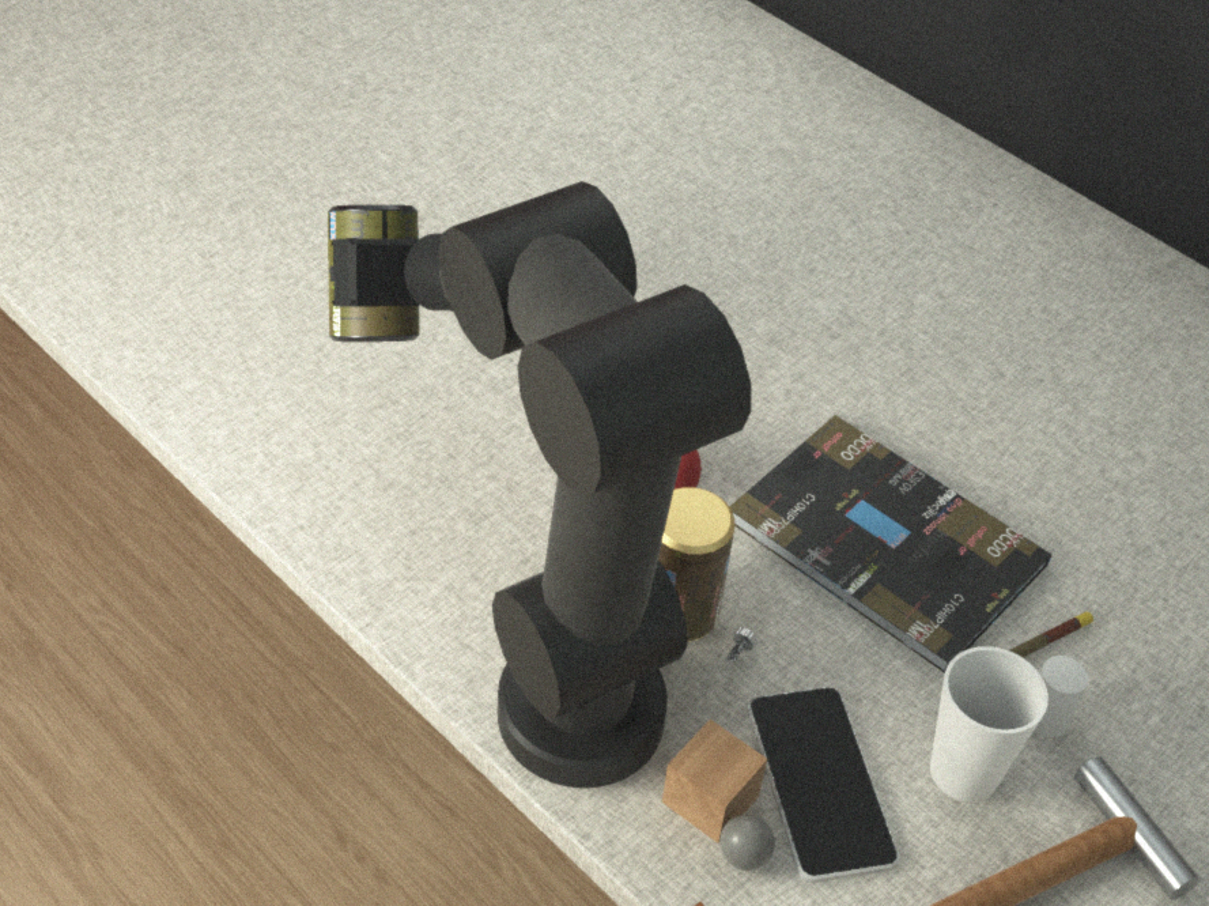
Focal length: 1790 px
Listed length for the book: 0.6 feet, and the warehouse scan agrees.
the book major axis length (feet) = 0.6
